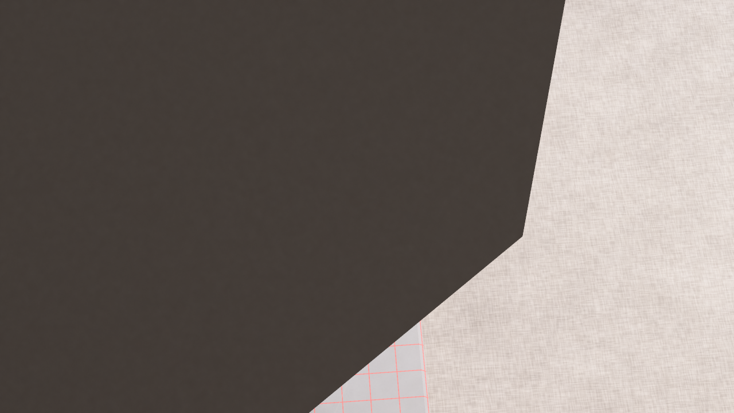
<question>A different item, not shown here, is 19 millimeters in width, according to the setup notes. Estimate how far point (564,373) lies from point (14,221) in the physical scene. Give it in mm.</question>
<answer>1113 millimeters.</answer>
